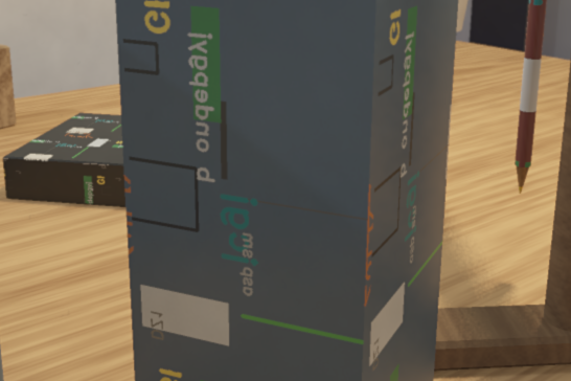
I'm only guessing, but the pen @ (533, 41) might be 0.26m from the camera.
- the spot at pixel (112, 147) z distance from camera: 0.505m
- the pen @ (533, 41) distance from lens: 0.364m
